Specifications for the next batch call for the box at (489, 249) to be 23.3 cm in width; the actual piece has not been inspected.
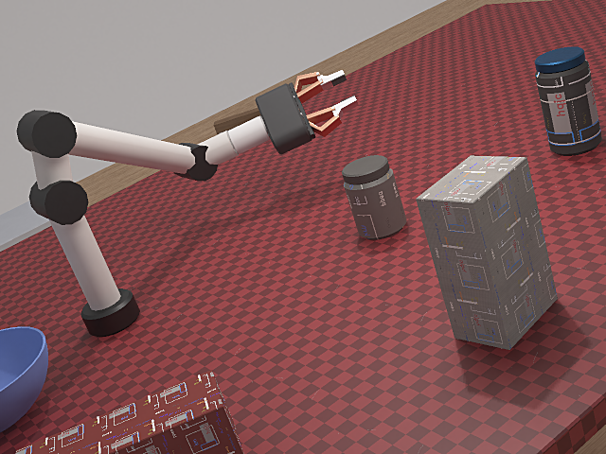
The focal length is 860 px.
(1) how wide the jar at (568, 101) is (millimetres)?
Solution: 70
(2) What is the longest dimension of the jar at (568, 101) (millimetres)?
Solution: 151
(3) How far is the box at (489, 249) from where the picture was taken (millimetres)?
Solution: 805
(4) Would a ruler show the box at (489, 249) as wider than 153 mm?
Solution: Nope
